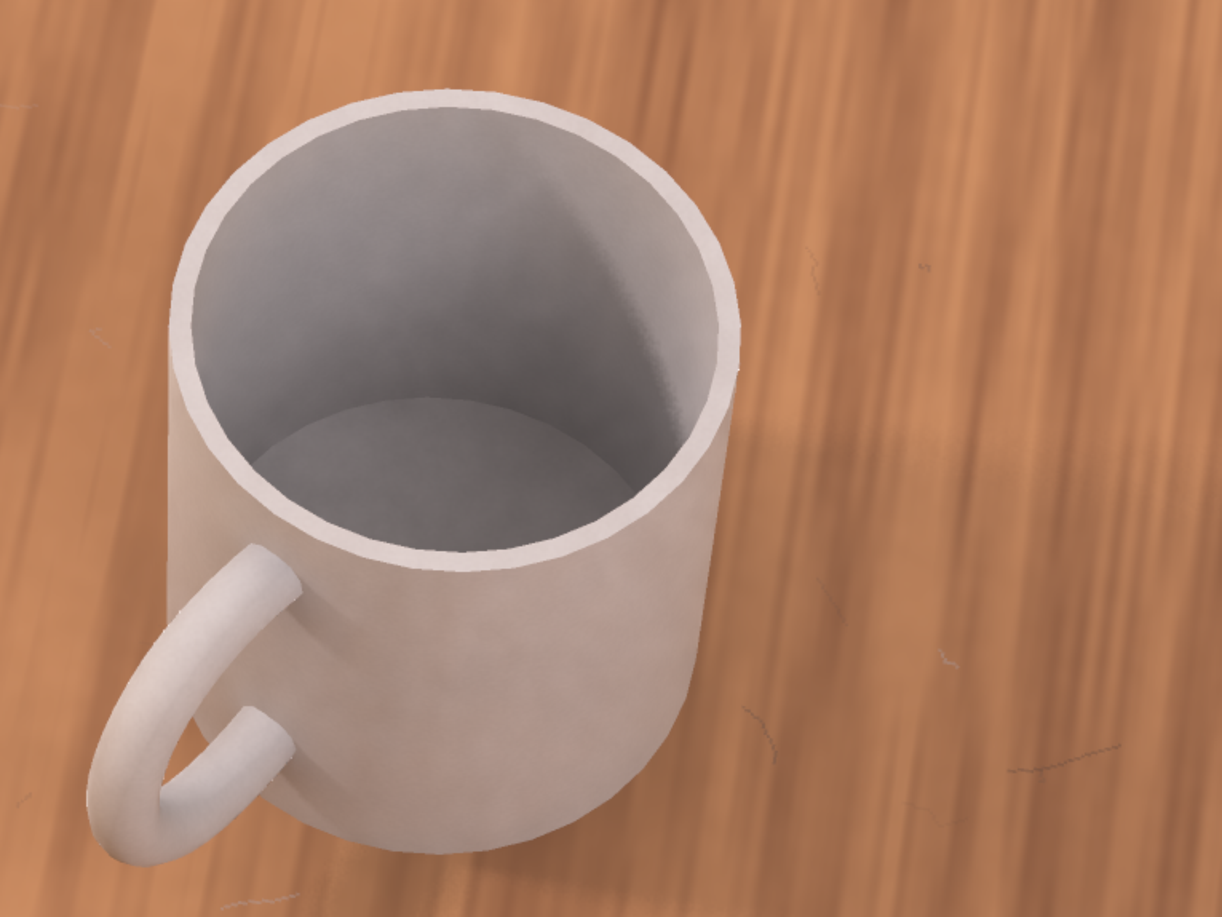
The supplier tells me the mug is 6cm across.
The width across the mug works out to 6cm.
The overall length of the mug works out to 9cm.
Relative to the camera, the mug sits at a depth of 77cm.
